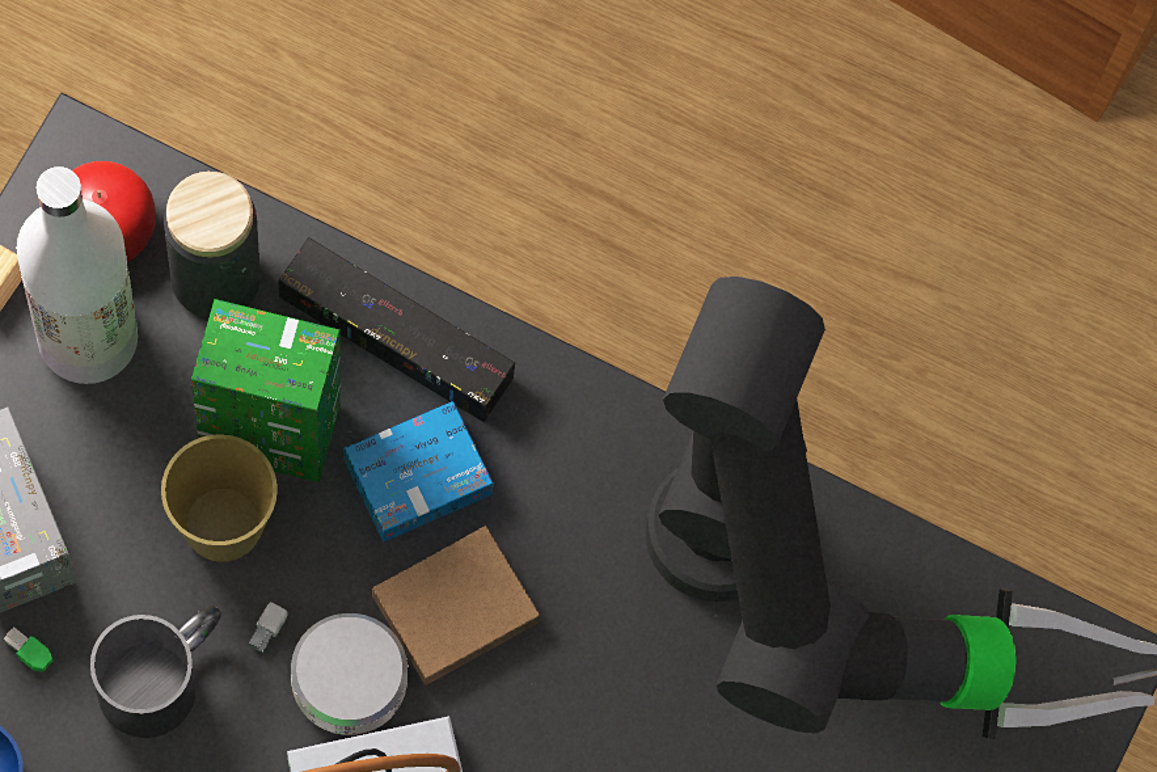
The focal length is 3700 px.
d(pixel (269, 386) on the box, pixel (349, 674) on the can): 0.23 meters
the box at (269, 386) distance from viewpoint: 2.6 meters
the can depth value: 2.68 meters
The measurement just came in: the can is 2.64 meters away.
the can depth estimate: 2.64 meters
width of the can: 0.08 meters
